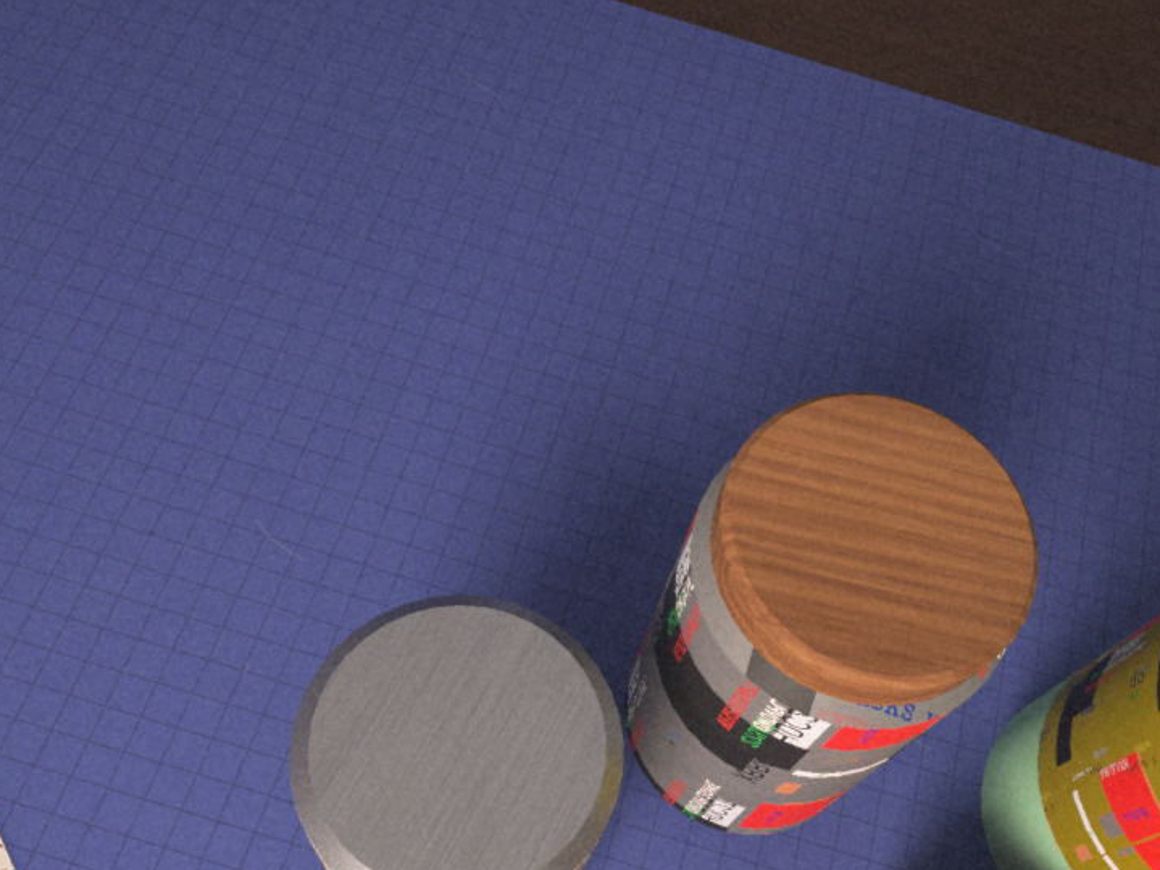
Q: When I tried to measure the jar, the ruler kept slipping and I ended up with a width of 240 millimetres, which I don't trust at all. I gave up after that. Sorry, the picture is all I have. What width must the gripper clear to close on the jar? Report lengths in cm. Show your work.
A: Distance from the camera ≈ 25.7 cm
Opposite edges: (687, 534), (957, 705)
Span in the image = √((957 − 687)² + (705 − 534)²) = 320 px
Focal length ≈ 1190 px
Actual span = distance from the camera × span in the image ÷ focal length = 25.7 × 320 ÷ 1190 = 6.9 cm
